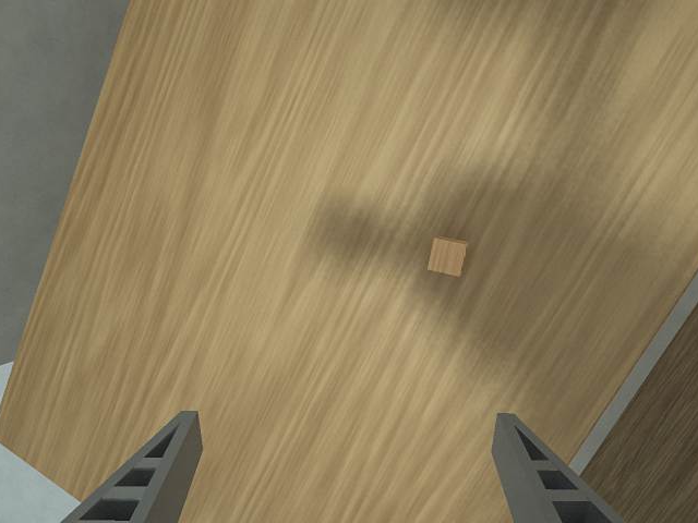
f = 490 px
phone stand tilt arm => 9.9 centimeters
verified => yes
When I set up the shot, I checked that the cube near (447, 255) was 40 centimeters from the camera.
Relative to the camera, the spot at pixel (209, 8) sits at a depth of 46.1 centimeters.
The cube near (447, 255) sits 40 centimeters from the camera.
